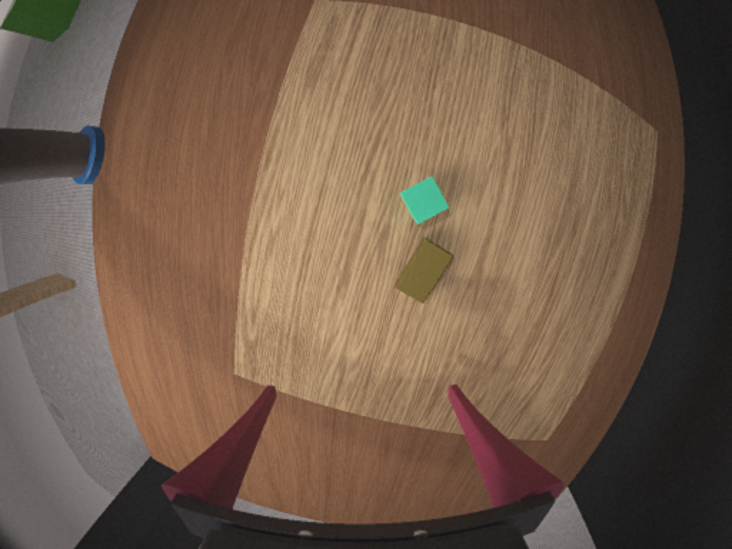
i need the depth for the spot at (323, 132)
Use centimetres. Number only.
23.2

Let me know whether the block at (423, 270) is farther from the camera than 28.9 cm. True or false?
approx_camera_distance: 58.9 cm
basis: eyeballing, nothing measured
false

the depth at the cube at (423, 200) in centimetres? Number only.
21.2

